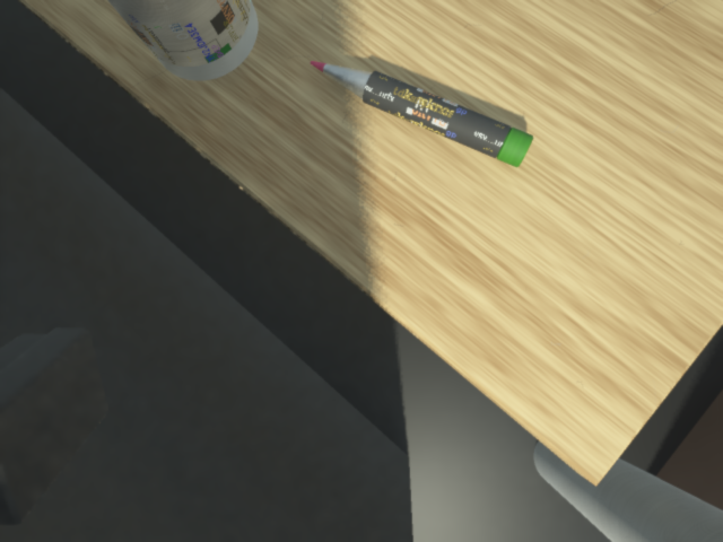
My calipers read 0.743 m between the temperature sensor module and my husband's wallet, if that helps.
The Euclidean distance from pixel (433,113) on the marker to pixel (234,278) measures 0.719 m.
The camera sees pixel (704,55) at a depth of 0.266 m.
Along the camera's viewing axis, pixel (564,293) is 0.252 m out.
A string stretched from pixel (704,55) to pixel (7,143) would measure 0.773 m.
